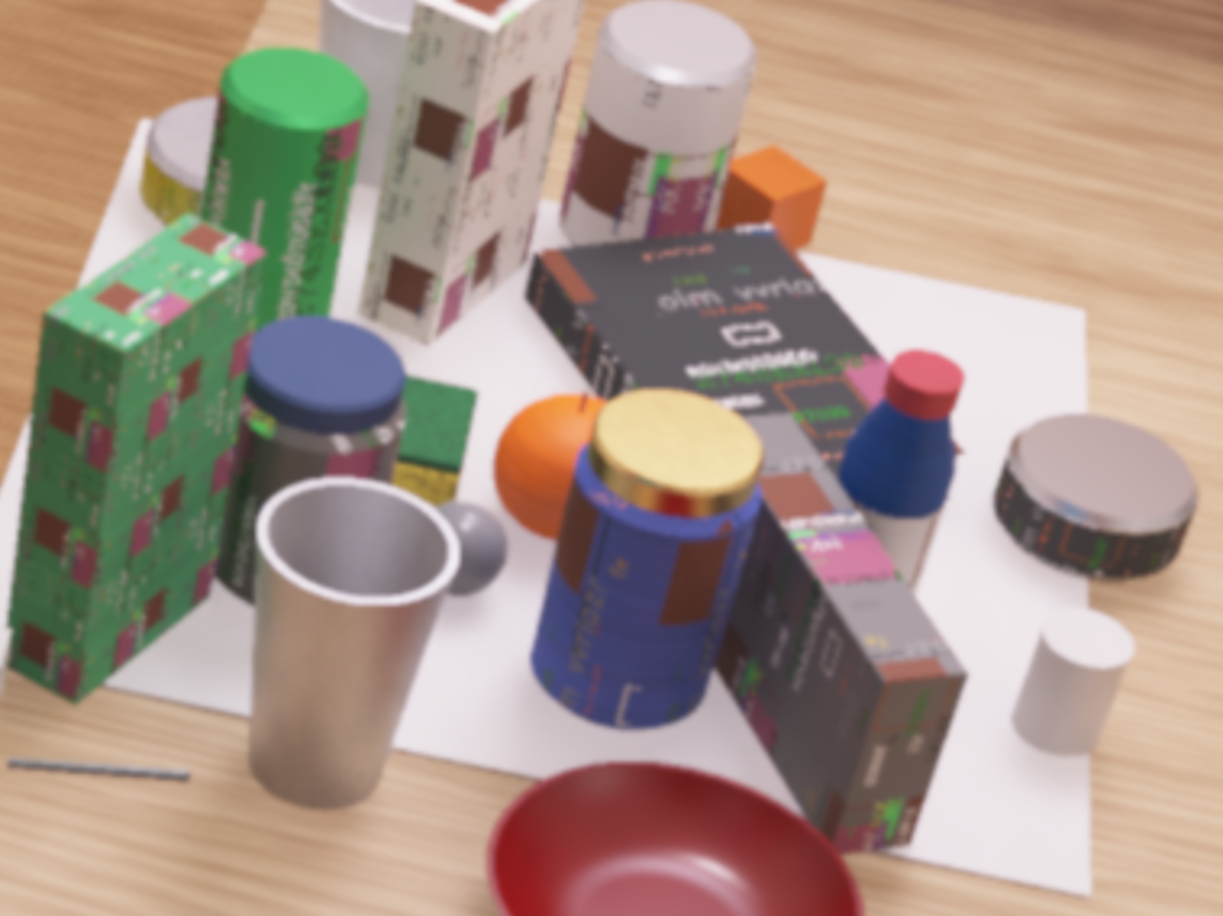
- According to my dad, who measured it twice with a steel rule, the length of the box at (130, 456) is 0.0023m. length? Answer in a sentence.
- I think there's been a mix-up: it looks like 0.19m, not 0.0023m.
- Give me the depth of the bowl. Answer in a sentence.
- The camera is 1.42m from the bowl.
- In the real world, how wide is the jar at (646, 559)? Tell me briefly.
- About 0.07m across.
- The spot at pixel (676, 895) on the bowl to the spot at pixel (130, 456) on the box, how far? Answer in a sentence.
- The distance is about 0.27m.
